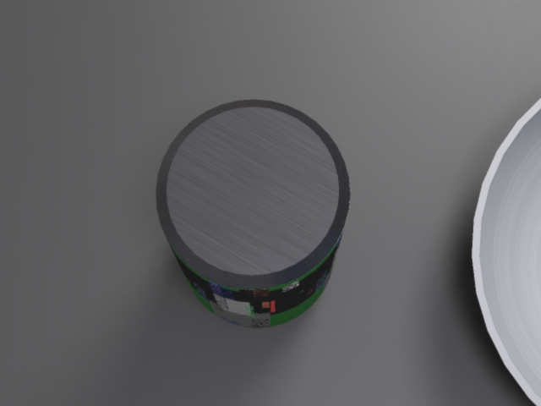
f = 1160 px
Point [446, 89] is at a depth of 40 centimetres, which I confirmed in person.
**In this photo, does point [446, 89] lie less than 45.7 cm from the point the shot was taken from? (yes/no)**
Yes

